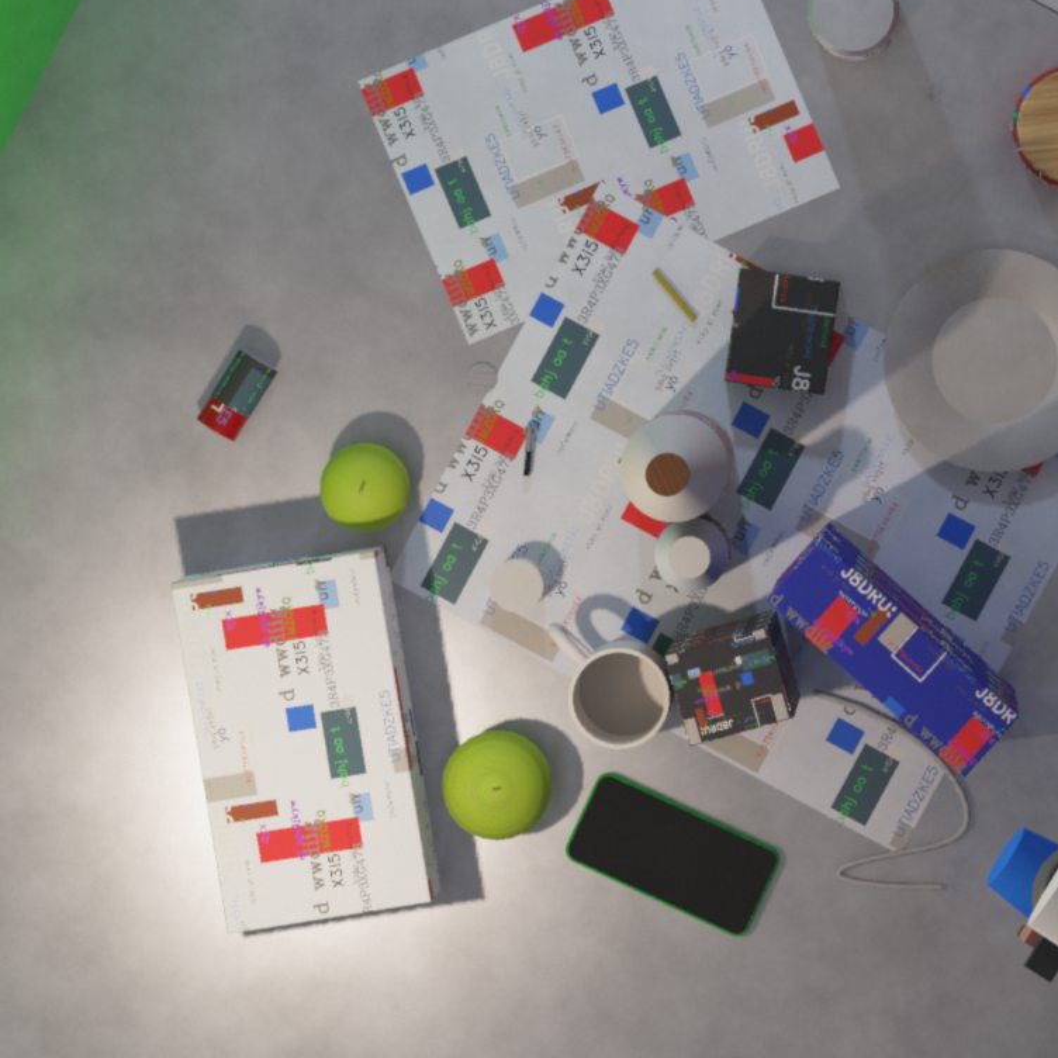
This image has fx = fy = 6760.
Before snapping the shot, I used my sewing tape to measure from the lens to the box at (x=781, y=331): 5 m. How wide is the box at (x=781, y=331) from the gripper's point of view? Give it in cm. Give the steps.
Depth = 500.0 cm (as stated)
Edge pixels: (731, 324), (832, 338)
Size in pixels = sqrt((832 - 731)**2 + (338 - 324)**2) = 102 px
Physical size = depth * size in pixels / focal length = 500.0 * 102 / 6760 = 7.5 cm
